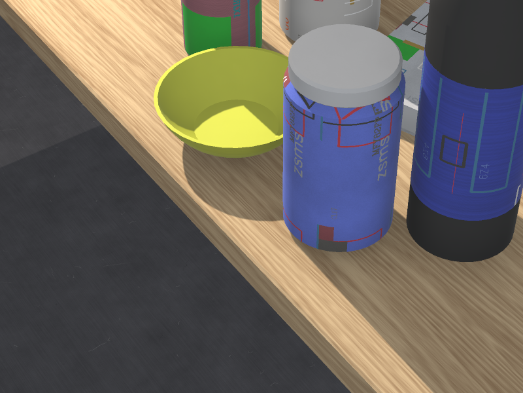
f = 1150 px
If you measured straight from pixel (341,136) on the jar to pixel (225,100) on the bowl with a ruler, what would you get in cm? Roughly 21.5 centimetres in a straight line.
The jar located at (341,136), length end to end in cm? It's 15.5 centimetres long.
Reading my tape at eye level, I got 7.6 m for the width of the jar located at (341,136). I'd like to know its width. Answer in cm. About 7.6 centimetres, going by the photo. Is 7.6 m a typo?
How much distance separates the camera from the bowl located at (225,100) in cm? Depth: 91.5 centimetres.
